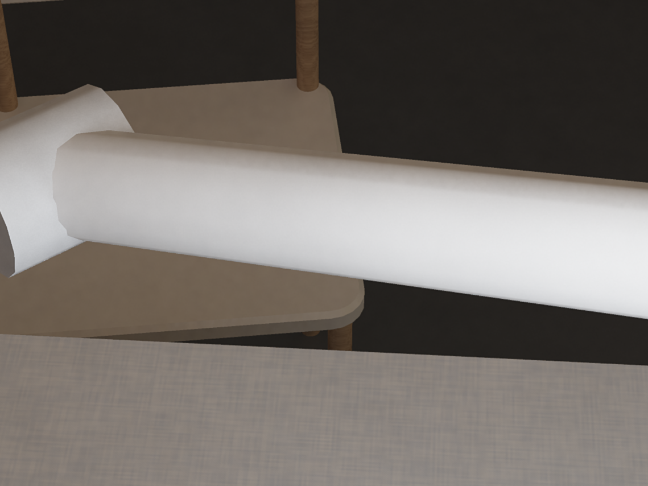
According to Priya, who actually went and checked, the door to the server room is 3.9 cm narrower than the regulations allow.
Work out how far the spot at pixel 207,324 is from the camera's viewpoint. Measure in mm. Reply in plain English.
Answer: I'd estimate 1917 mm.
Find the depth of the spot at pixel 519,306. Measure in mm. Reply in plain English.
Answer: Approximately 2561 mm.
